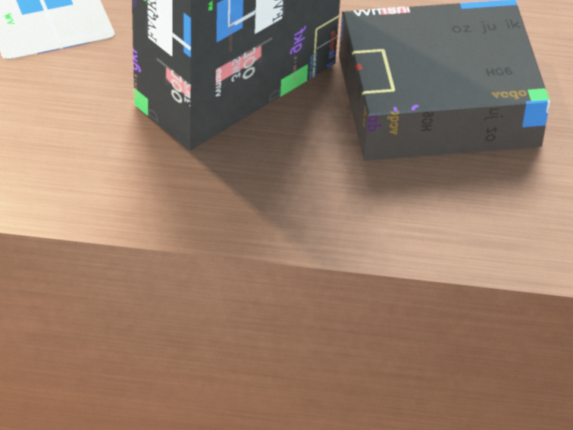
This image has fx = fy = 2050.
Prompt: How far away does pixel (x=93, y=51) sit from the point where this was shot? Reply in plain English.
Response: About 37.5 inches.

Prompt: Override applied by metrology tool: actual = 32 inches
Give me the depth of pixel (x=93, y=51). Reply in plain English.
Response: From what you told me, 32 inches.

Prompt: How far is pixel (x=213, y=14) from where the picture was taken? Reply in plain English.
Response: 29 inches from the camera.

